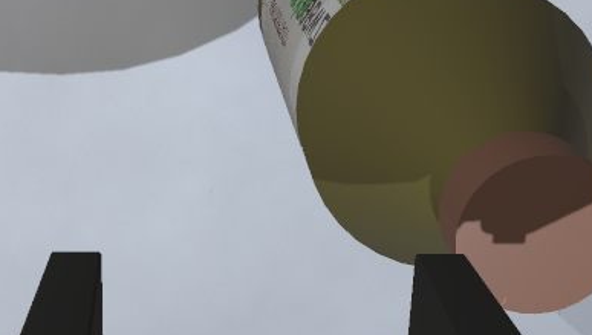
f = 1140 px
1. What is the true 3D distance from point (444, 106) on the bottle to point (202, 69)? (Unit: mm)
177 mm
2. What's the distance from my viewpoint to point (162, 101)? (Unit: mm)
394 mm
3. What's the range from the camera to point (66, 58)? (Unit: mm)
385 mm
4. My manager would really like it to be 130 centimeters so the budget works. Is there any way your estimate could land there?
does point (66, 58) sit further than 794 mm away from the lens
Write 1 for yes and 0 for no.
0
